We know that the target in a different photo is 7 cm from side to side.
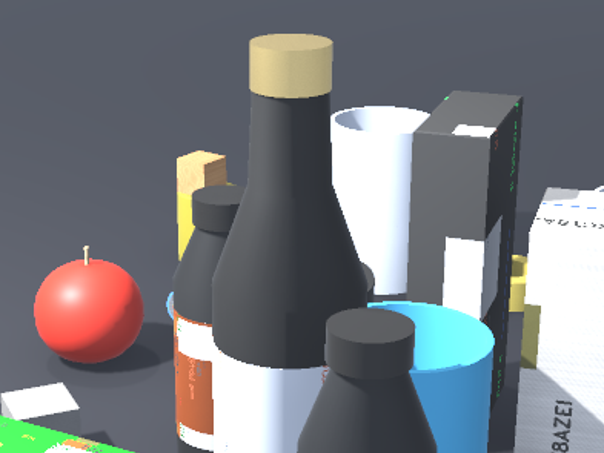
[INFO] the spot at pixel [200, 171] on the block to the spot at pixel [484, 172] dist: 30.5 cm.
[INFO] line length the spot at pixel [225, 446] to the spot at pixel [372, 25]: 124.1 cm.
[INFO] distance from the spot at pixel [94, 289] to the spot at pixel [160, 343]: 7.1 cm.
